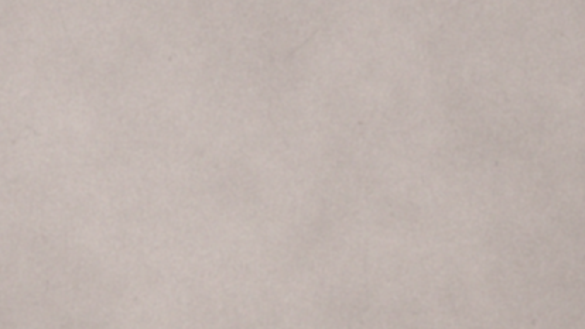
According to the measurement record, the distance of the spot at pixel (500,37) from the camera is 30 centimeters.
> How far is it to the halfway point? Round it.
15 centimeters.
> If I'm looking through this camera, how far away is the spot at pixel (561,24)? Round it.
30 centimeters.
